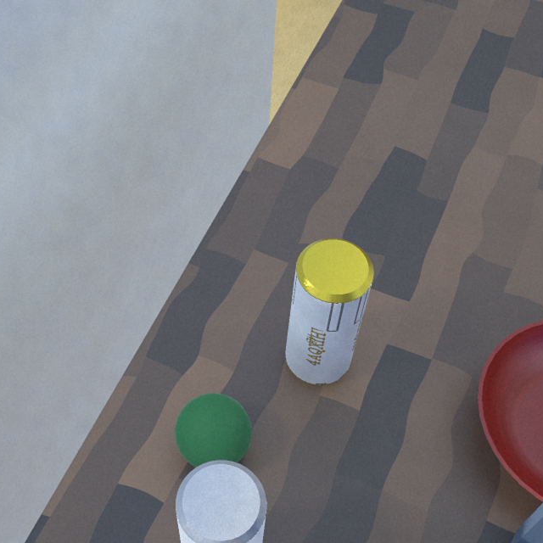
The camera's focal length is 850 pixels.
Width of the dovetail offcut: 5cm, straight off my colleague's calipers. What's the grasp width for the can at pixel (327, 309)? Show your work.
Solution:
Distance from the camera: about 60.1 cm
Edges: (292, 302), (362, 320)
Apparent size = sqrt((362 - 292)^2 + (320 - 302)^2) = 72 px
Physical size = distance from the camera * apparent size / focal length = 60.1 * 72 / 850 = 5.1 cm
